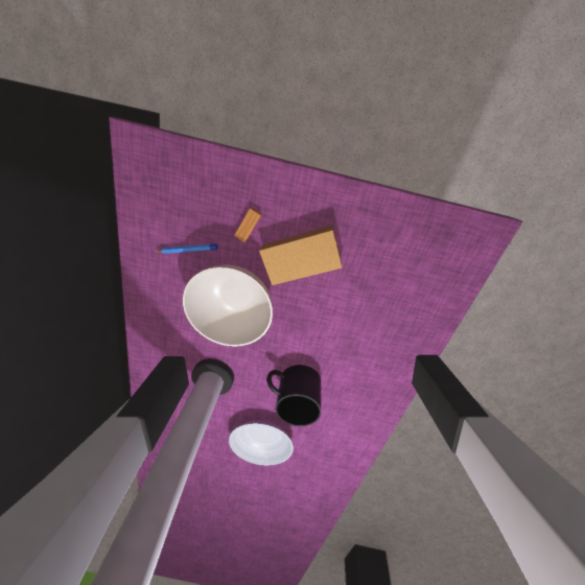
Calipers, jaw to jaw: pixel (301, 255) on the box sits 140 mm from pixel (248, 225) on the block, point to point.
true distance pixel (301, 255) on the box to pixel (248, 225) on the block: 140 mm.
